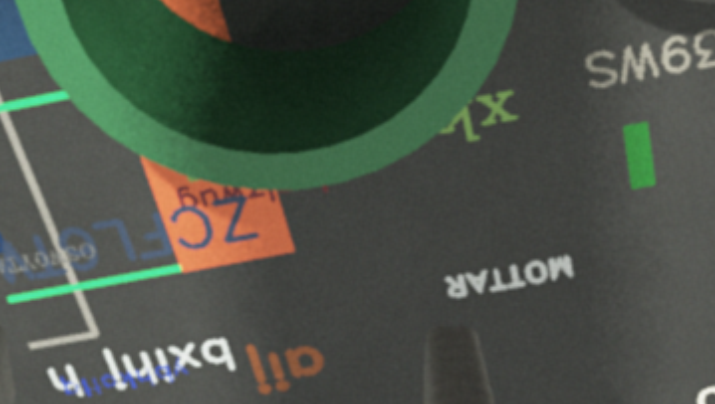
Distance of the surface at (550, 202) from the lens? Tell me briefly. Around 11.7 inches.
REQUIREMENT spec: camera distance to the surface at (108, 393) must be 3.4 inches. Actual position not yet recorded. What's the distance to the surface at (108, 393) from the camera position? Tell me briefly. Somewhere near 13 inches.
